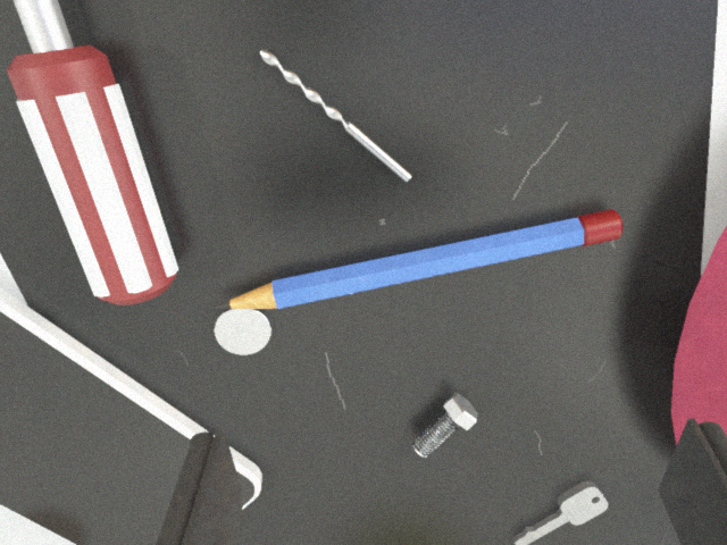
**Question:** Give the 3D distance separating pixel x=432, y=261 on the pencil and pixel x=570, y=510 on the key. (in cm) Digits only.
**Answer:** 14.4

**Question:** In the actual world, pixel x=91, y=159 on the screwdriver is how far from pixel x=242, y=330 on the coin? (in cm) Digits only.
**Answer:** 7.5

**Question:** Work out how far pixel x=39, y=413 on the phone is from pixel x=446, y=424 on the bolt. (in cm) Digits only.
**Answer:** 14.2

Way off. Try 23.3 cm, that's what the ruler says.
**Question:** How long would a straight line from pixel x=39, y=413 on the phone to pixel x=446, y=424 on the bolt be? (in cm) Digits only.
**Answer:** 23.3

